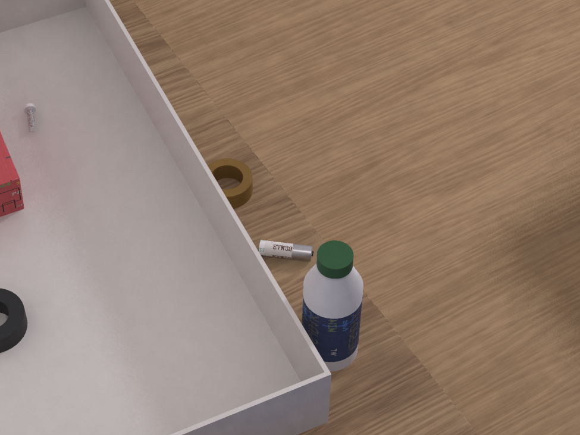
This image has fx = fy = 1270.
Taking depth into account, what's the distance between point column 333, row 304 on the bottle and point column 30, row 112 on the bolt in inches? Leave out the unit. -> 17
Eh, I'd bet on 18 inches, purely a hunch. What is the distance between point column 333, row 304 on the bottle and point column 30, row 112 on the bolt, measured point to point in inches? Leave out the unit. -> 17
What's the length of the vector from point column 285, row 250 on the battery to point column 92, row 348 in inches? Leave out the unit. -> 8
